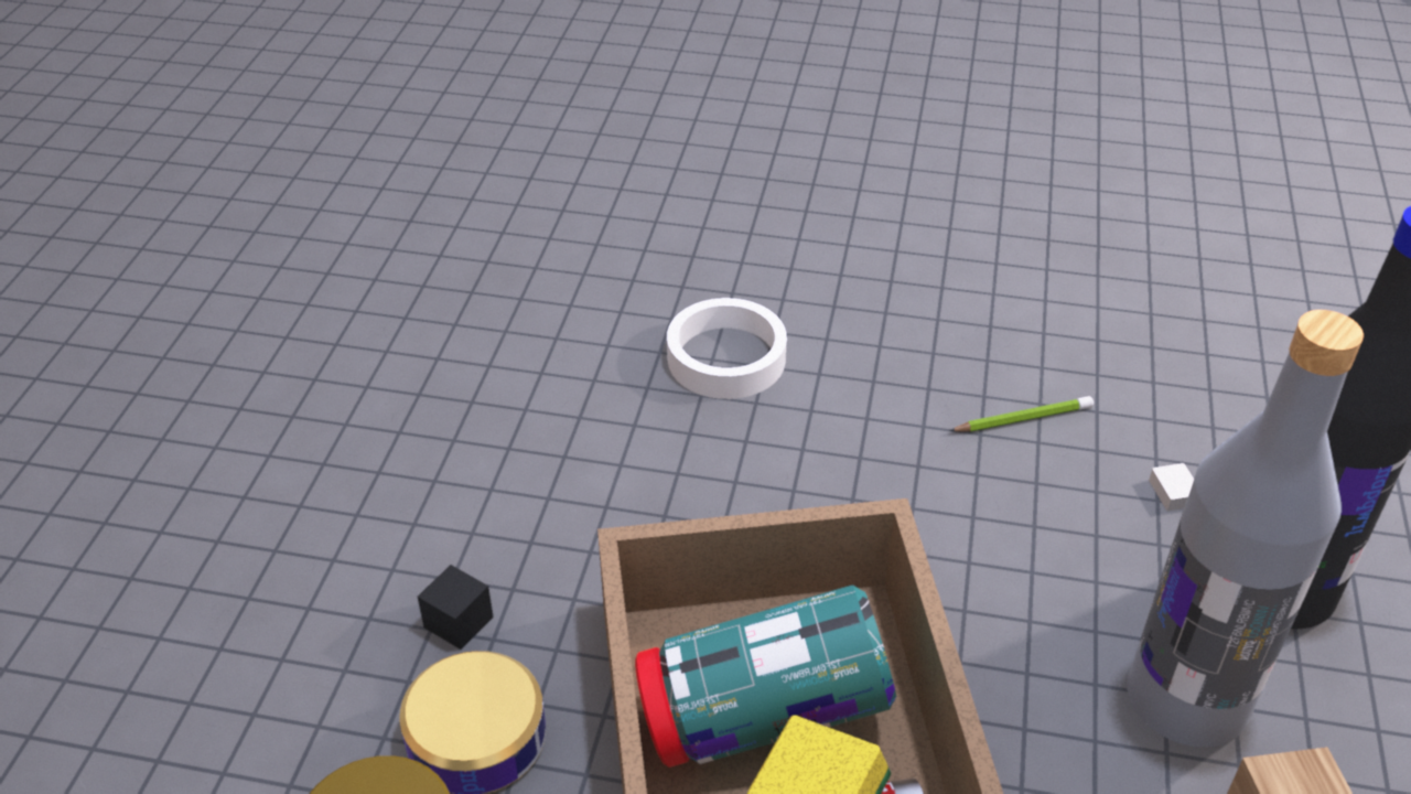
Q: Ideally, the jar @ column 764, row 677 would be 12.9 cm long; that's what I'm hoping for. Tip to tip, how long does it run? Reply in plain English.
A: The overall length of the jar @ column 764, row 677 works out to 14.1 cm.
